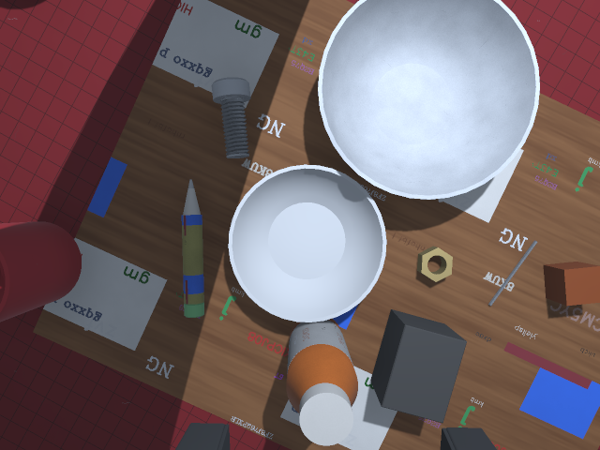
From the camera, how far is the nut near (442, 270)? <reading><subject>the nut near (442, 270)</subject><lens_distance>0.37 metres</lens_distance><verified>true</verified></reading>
0.37 metres, going by the figure you gave.

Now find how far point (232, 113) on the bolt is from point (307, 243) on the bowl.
Straight line: 0.13 metres.

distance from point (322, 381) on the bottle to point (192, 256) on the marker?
I get 0.16 metres.

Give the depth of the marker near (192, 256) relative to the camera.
The depth is 0.36 metres.

